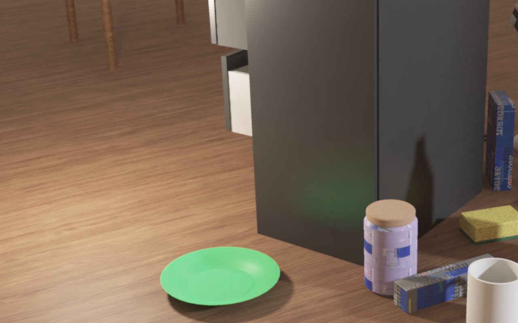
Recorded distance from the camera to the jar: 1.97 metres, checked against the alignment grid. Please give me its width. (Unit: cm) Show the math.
Depth ≈ 197.0 cm (your figure)
Opposite edges: (364, 247), (417, 247)
Size in pixels = 417 − 364 = 53 px
Focal length ≈ 990 px
True size = depth × size in pixels ÷ focal length = 197.0 × 53 ÷ 990 = 10.5 cm
